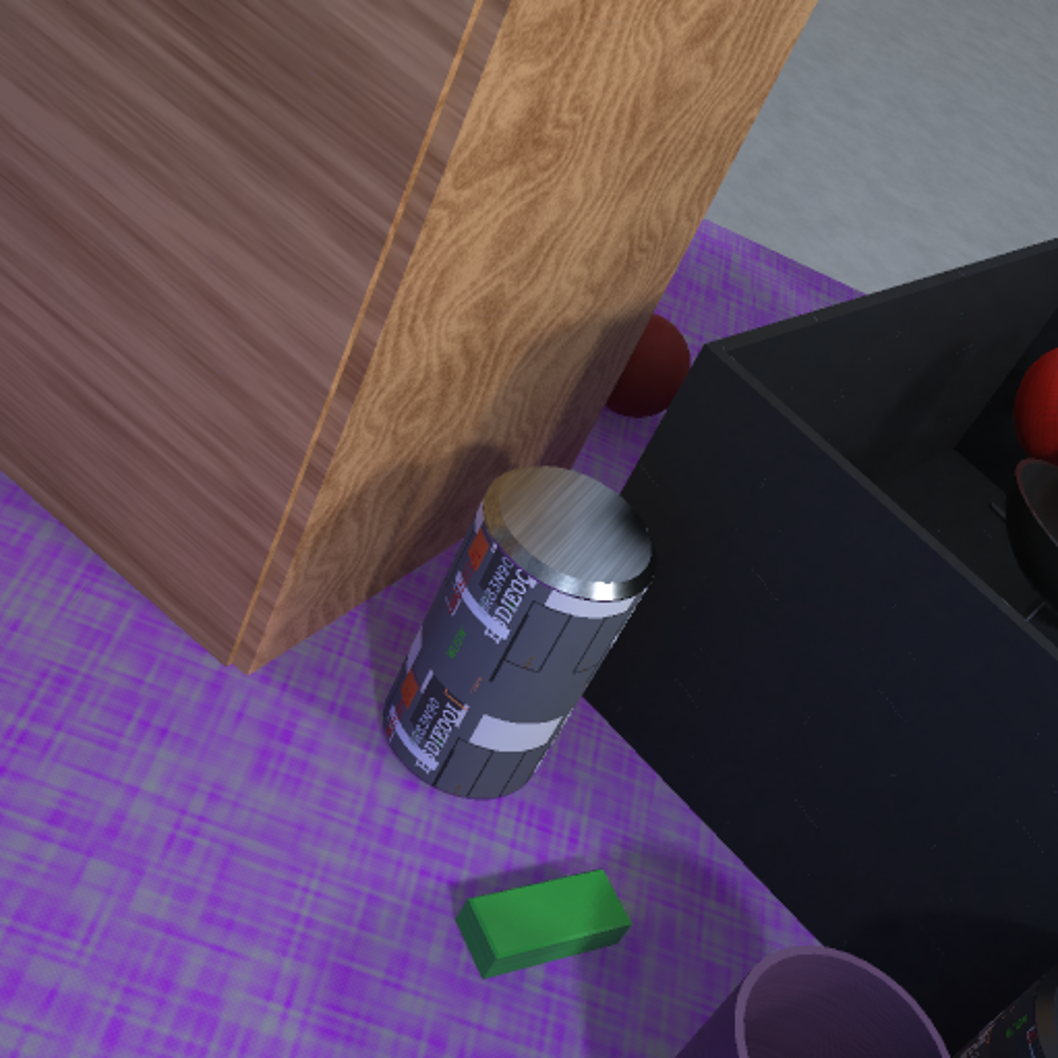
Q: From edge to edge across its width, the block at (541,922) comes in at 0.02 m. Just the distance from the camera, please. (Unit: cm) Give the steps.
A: Actual size = 2.0 cm (given)
Edges: (534, 884), (552, 958)
Size in pixels = sqrt((552 - 534)^2 + (958 - 884)^2) = 76 px
Focal length: about 1480 px
Distance = focal length * actual size / size in pixels = 1480 * 2.0 / 76 = 38.9 cm
